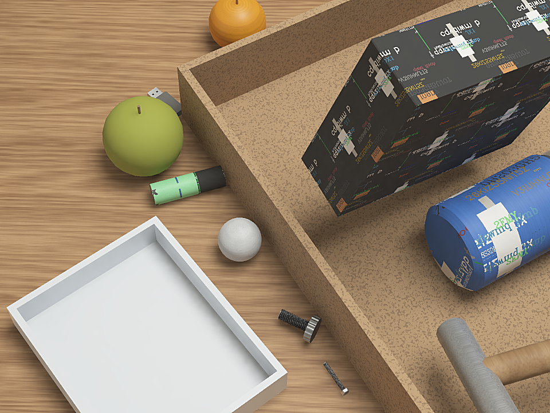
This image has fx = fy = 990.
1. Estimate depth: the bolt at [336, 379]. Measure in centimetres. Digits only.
84.6
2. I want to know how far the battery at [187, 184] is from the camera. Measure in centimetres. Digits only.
93.5
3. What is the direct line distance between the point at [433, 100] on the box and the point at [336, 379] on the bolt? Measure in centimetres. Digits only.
27
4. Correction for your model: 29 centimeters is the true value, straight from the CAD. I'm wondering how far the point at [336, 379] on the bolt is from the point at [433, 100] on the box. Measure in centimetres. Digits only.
29
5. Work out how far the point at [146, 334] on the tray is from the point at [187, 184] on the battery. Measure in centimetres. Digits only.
16.2
